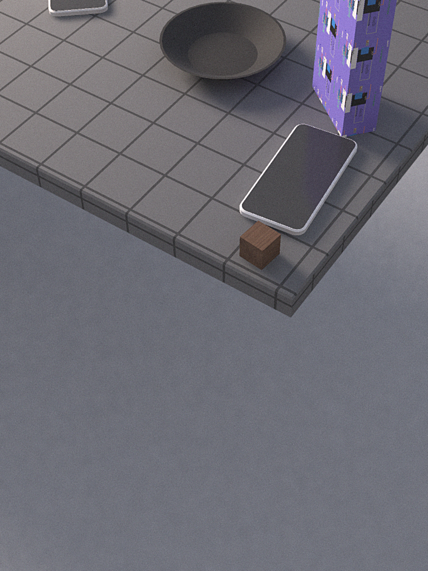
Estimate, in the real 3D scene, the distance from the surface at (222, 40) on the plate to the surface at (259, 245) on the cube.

~0.347 m

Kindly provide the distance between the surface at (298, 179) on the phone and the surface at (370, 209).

~0.08 m

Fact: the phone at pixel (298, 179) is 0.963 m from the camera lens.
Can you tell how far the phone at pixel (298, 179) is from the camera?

0.963 m

